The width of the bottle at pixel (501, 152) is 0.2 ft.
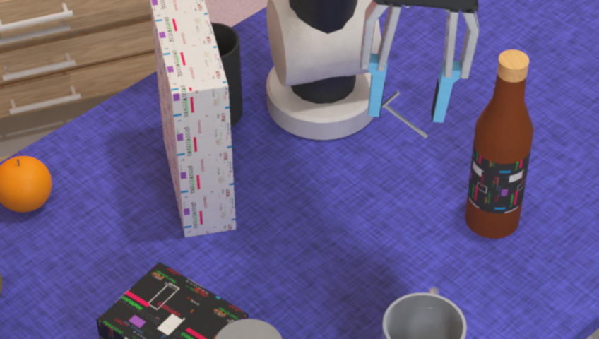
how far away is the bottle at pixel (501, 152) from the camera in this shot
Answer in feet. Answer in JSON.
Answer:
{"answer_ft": 4.8}
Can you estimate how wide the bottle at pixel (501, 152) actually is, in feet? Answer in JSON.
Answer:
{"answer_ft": 0.2}
